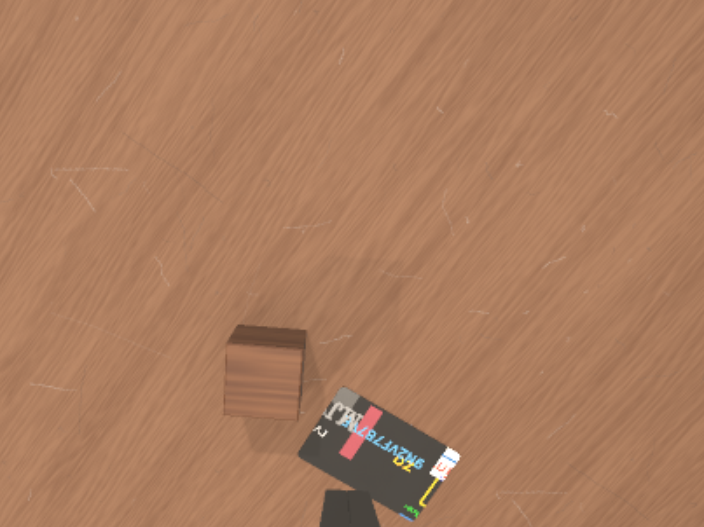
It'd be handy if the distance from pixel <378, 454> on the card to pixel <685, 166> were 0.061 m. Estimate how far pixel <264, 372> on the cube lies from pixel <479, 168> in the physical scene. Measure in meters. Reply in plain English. Roughly 0.162 m.
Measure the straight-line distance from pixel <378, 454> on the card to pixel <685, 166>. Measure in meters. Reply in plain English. That's roughly 0.238 m.
